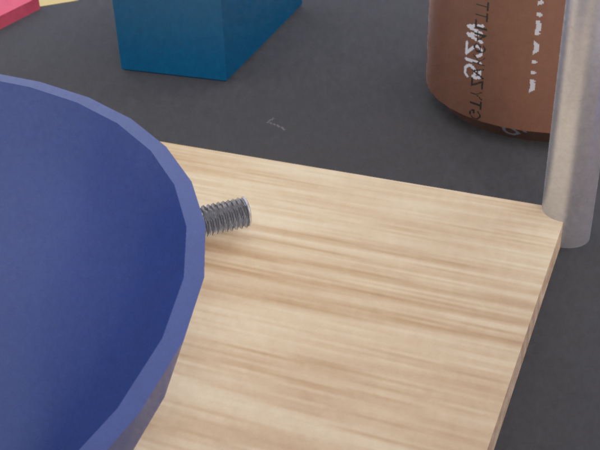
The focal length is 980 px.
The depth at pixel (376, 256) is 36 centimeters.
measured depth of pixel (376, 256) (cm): 36
